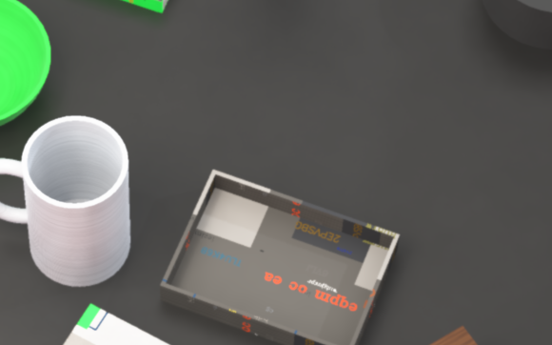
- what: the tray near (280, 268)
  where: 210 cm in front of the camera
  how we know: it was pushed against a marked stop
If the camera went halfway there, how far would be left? It works out to 105 cm.
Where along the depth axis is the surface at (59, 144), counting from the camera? The camera is 204 cm from the surface at (59, 144).
